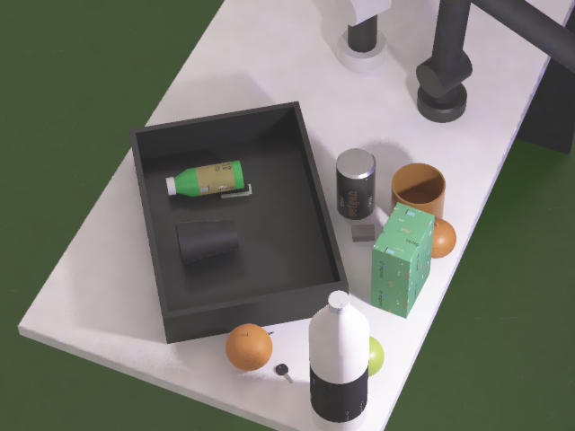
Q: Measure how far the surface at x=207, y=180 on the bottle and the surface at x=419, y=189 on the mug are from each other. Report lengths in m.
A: roughly 0.36 m
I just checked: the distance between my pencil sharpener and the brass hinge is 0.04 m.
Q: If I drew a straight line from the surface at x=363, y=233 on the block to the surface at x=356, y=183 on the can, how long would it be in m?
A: roughly 0.1 m
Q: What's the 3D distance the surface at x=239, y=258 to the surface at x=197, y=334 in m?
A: roughly 0.17 m
